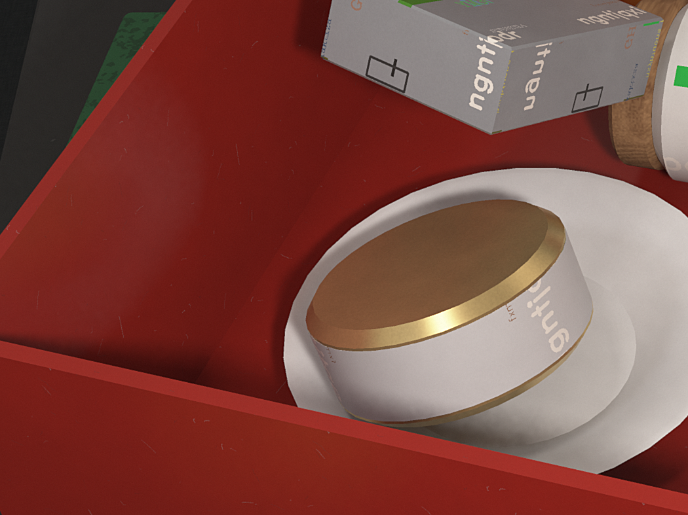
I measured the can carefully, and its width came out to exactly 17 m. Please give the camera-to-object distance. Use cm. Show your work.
17 m can't be right, so I'll go by the picture.
Actual size ≈ 8.3 cm
Edge pixels: (323, 365), (578, 263)
Size in the image = √((578 - 323)² + (365 - 263)²) = 275 px
Focal length ≈ 2170 px
Depth = focal length × actual size / size in the image = 2170 × 8.3 / 275 = 65.5 cm
